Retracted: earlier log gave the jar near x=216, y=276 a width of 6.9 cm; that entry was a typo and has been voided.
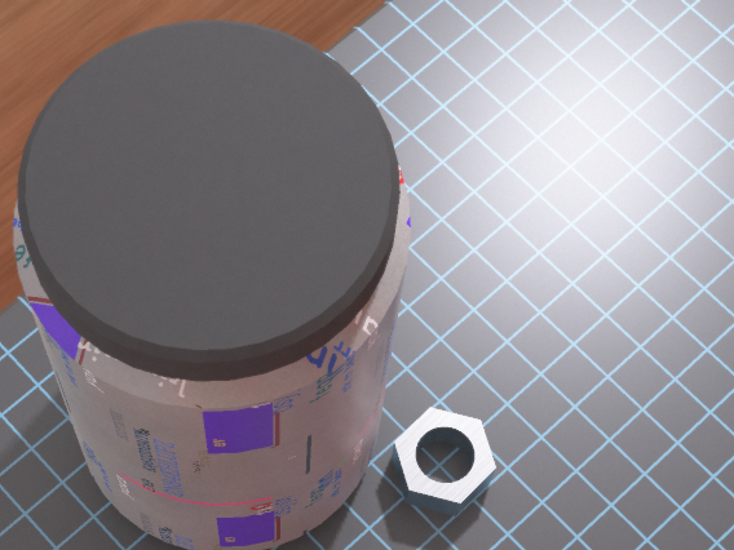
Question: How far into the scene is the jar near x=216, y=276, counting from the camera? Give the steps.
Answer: Real size ≈ 8.5 cm
Edges: (17, 261), (398, 309)
Apparent size = √((398 − 17)² + (309 − 261)²) = 384 px
Focal length ≈ 1670 px
Depth = focal length × real size / apparent size = 1670 × 8.5 / 384 = 37.0 cm
